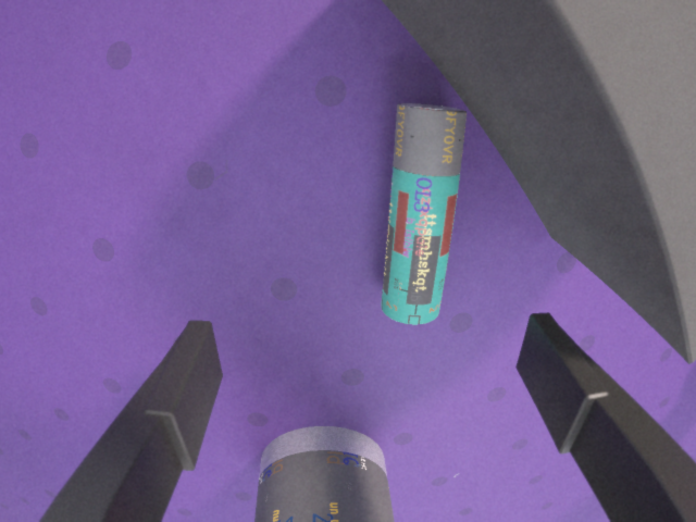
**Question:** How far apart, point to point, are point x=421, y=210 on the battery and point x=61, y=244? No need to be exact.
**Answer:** about 0.14 metres

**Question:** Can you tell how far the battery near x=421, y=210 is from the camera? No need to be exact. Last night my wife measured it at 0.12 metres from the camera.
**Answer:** 0.12 metres

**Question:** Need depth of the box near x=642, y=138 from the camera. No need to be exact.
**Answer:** about 0.05 metres

